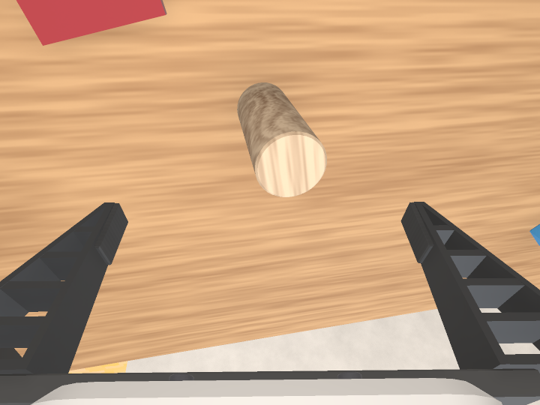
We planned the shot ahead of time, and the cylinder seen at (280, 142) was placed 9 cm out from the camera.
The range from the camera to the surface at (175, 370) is 43 cm.
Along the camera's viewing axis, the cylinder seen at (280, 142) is 9 cm out.
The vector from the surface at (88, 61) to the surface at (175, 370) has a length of 42 cm.
